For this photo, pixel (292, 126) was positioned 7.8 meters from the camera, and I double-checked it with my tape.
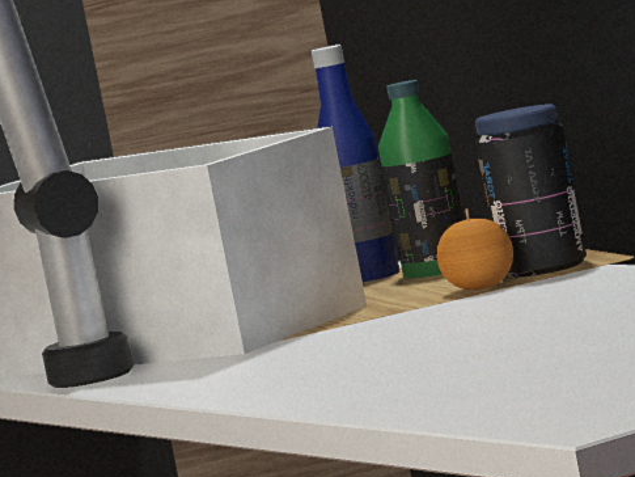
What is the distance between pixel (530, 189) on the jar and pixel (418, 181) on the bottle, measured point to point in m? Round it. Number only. 0.2
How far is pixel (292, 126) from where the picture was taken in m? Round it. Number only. 7.8
